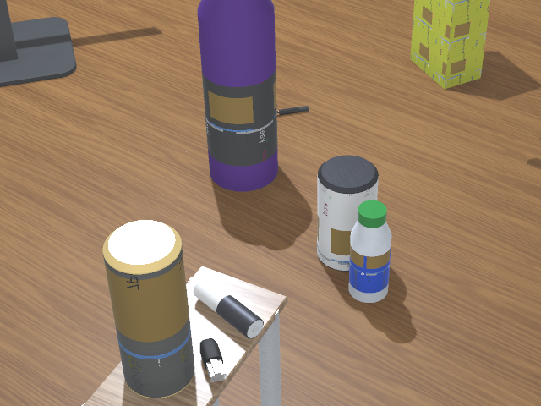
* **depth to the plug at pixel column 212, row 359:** 0.77 meters.
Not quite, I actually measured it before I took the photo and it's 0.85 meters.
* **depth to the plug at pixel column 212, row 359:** 0.85 meters.
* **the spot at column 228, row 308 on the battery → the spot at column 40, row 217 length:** 0.58 meters.
